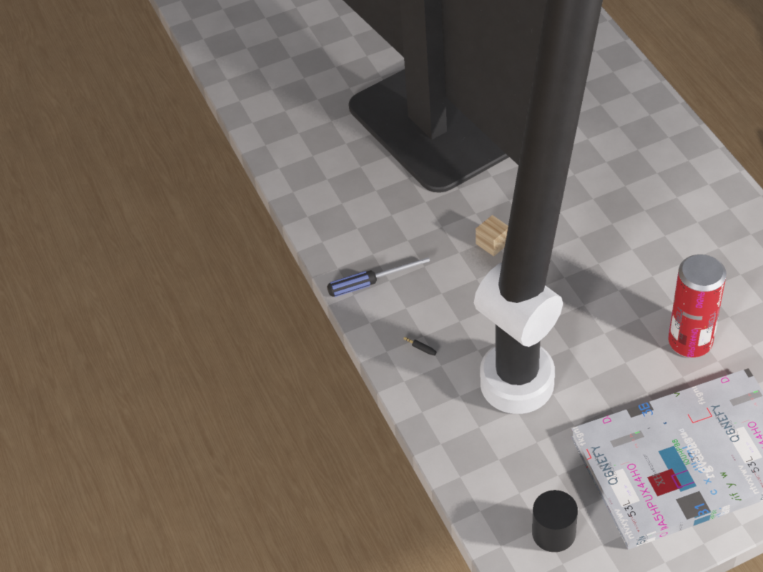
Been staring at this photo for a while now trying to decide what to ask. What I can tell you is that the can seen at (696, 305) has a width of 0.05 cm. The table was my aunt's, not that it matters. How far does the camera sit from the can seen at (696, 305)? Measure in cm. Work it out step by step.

0.05 cm can't be right, so I'll go by the picture.
Physical size ≈ 5.1 cm
Edges: (673, 301), (718, 310)
Size in the image = √((718 - 673)² + (310 - 301)²) = 46 px
Focal length ≈ 1420 px
Distance from the camera = focal length · physical size / size in the image = 1420 · 5.1 / 46 = 157.4 cm
